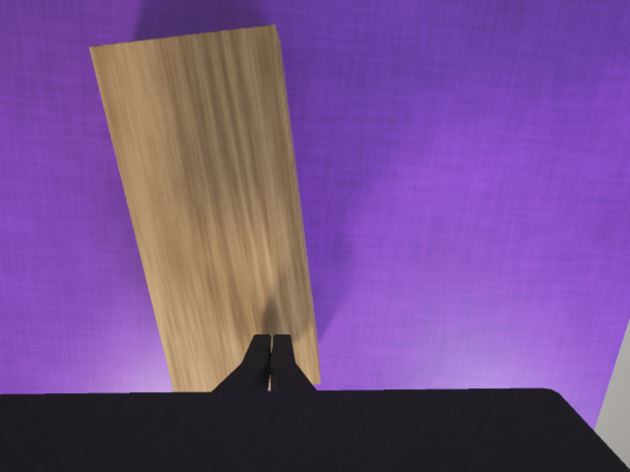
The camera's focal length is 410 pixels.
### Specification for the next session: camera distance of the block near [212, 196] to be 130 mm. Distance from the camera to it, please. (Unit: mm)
It's roughly 136 mm from the lens.

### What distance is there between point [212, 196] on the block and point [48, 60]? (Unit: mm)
My estimate is 82 mm.

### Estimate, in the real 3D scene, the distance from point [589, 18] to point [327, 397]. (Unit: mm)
164 mm or so.

